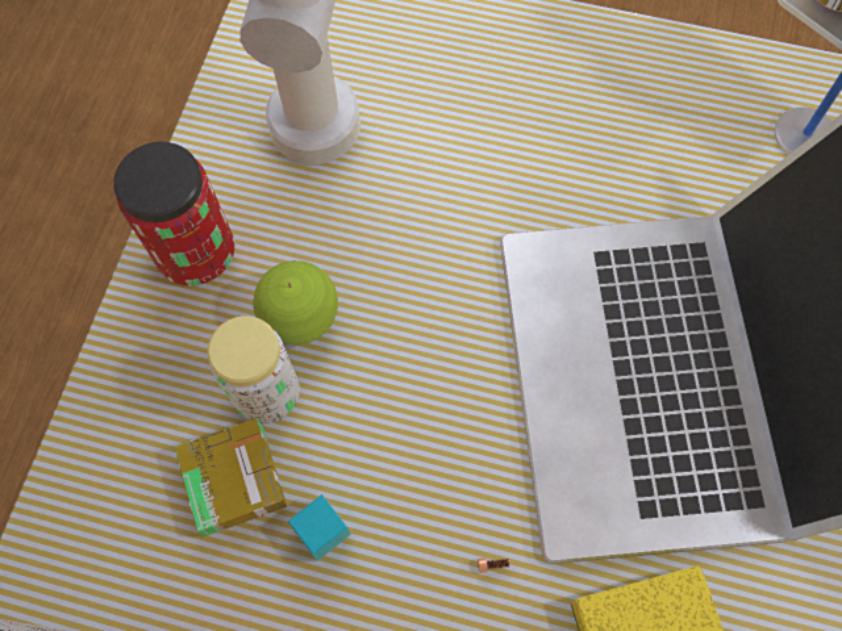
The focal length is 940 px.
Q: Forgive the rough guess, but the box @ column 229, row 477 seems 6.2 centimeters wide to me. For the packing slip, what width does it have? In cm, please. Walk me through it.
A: Depth ≈ 83.3 cm
Edge pixels: (187, 492), (273, 462)
Span in pixels = √((273 − 187)² + (492 − 462)²) = 91 px
Actual span = depth × span in pixels / focal length = 83.3 × 91 / 940 = 8.1 cm
